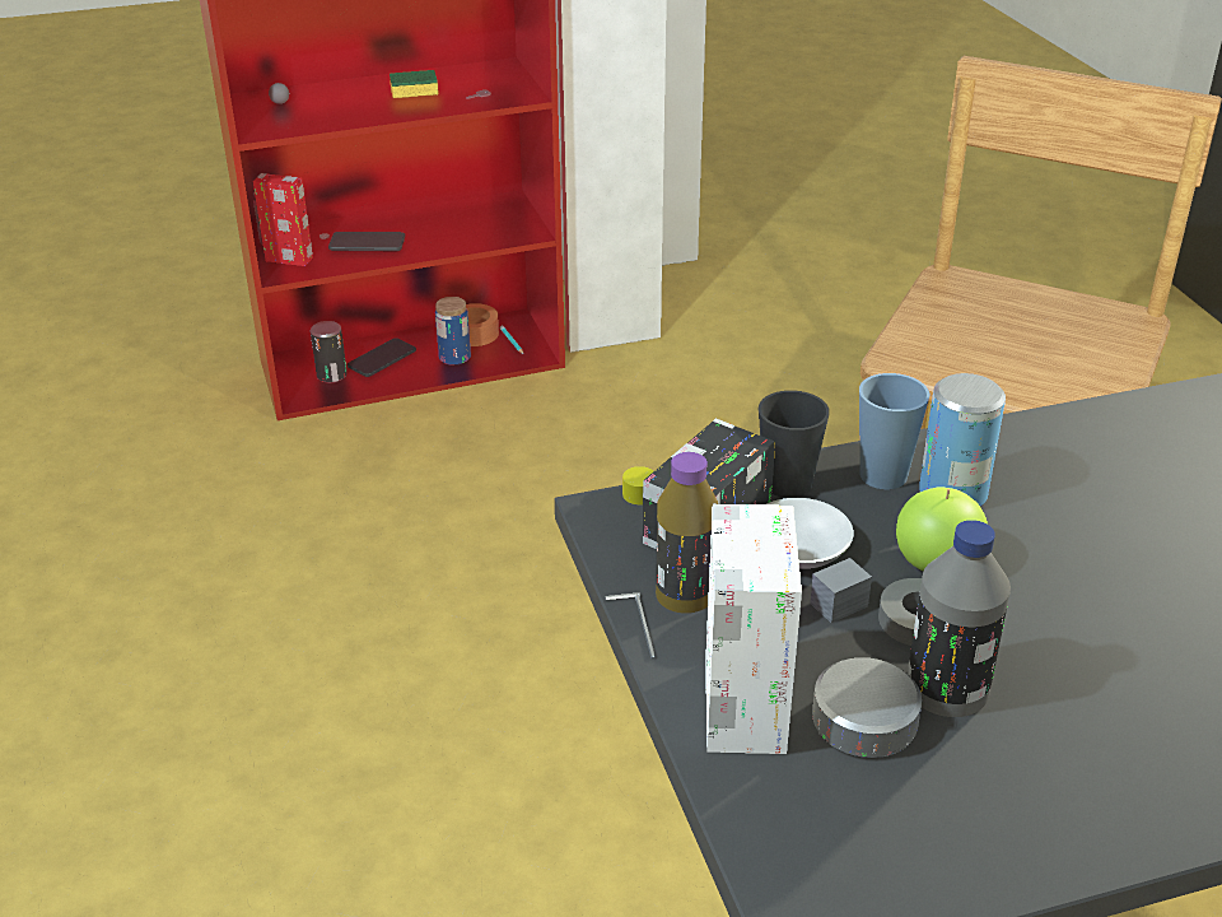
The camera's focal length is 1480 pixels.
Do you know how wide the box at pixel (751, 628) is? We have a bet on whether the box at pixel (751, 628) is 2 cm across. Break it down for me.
Depth ≈ 109.7 cm
Opposite edges: (708, 627), (797, 631)
Size in pixels = √((797 - 708)² + (631 - 627)²) = 89 px
Physical size = depth · size in pixels / focal length = 109.7 · 89 / 1480 = 6.6 cm
